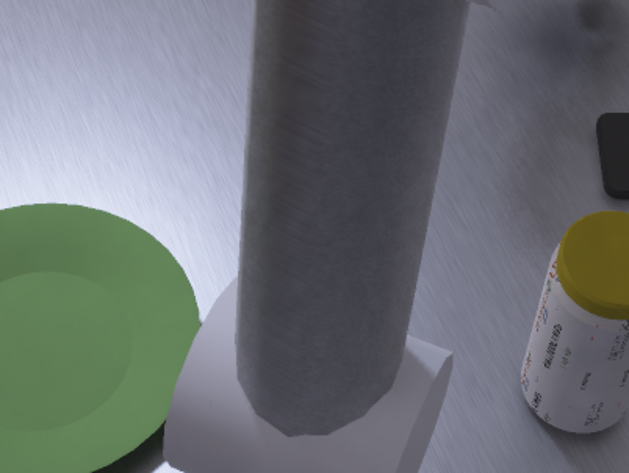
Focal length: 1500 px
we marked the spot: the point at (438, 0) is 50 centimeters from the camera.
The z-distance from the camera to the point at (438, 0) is 50 centimeters.
